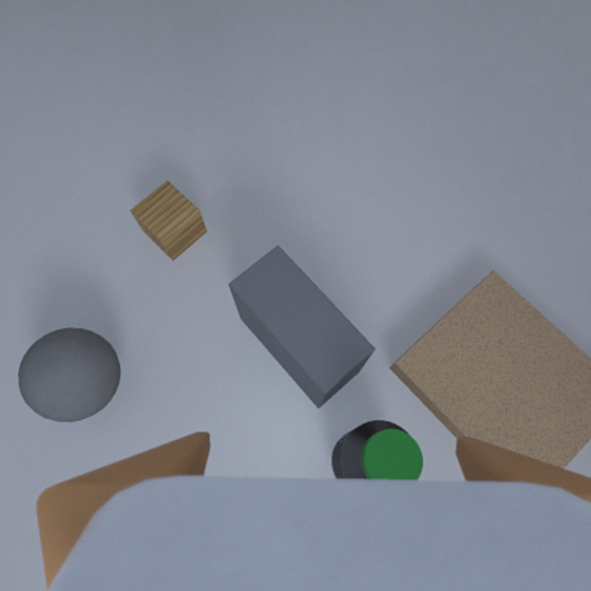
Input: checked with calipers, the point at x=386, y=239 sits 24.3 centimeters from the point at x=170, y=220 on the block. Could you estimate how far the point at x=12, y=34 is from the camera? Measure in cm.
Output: around 66.5 centimeters
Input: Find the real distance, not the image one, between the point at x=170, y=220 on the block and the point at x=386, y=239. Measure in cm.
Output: 24.3 centimeters
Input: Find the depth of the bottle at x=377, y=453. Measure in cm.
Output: around 33.5 centimeters
